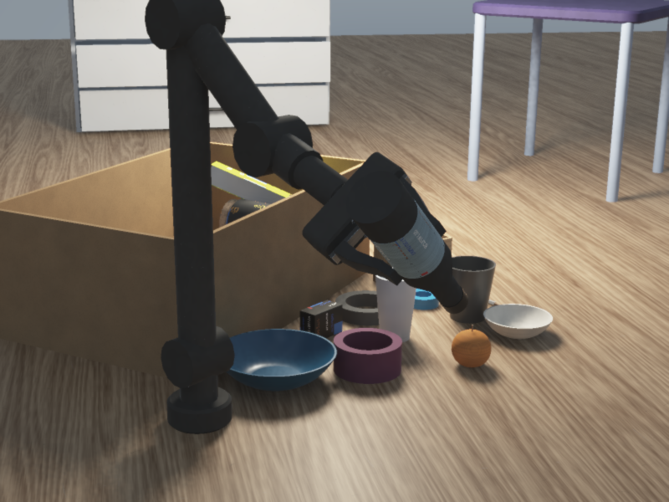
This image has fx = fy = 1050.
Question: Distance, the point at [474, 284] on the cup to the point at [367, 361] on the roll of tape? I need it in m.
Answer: 0.31 meters

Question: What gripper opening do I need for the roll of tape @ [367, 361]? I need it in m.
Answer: 0.1 meters

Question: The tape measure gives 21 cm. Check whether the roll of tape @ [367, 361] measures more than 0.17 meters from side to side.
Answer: yes

